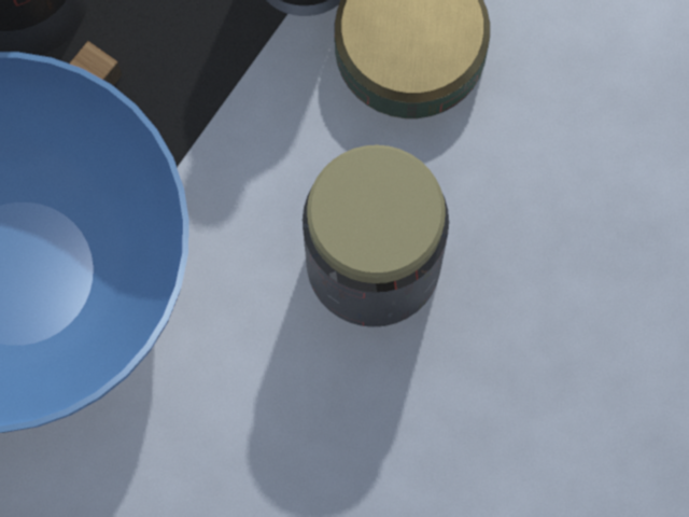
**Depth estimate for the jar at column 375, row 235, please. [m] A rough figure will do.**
0.83

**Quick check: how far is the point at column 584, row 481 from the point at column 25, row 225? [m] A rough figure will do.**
0.33

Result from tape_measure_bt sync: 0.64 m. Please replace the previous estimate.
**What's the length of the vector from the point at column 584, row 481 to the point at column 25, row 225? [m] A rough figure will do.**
0.64

